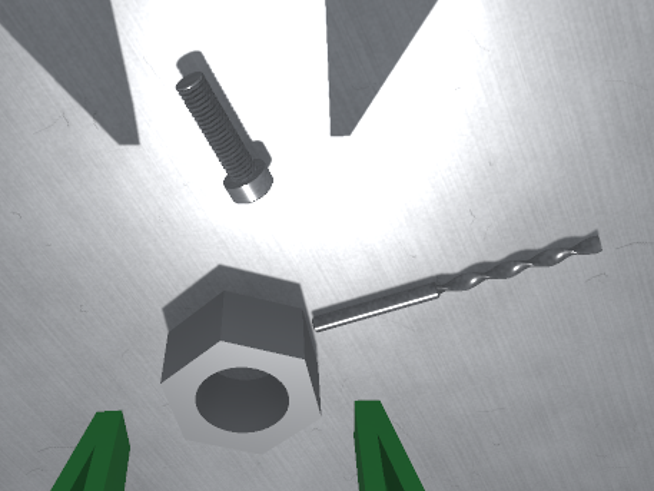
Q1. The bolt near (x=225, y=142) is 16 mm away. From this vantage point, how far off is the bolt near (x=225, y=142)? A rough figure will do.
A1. Roughly 16cm. The 16 mm figure must have the wrong number or unit.

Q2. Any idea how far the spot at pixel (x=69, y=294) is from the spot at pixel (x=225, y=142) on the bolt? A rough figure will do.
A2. About 6cm

